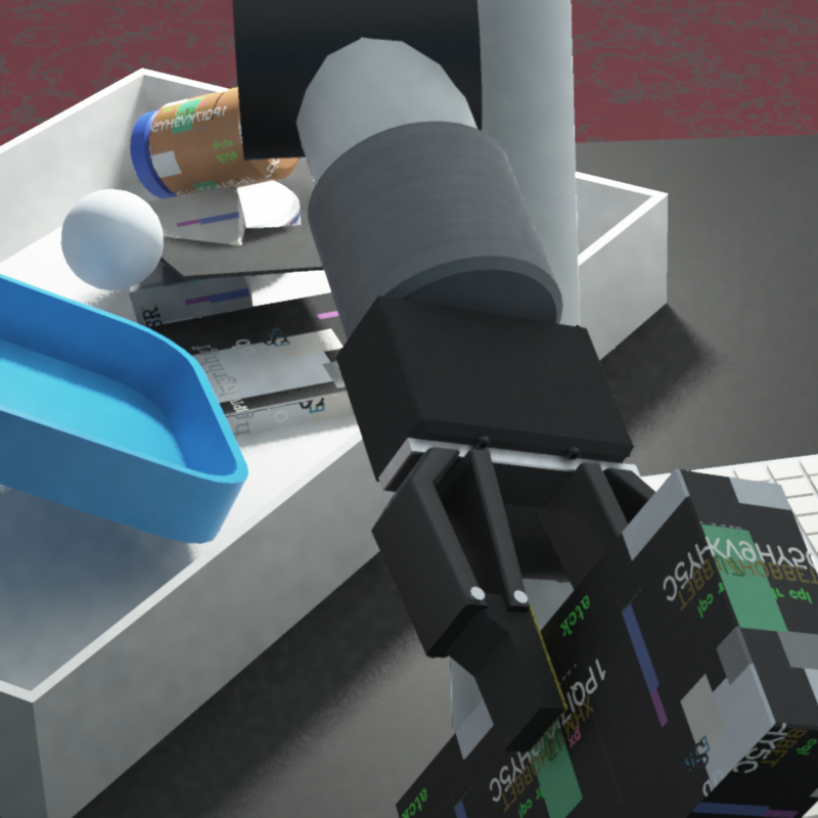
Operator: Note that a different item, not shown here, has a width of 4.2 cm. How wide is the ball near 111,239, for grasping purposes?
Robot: approximately 5.8 cm
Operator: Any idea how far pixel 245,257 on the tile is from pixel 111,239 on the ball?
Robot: approximately 8.3 cm
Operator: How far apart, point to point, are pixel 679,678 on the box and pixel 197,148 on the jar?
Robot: approximately 98.9 cm
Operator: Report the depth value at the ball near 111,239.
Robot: approximately 155.6 cm
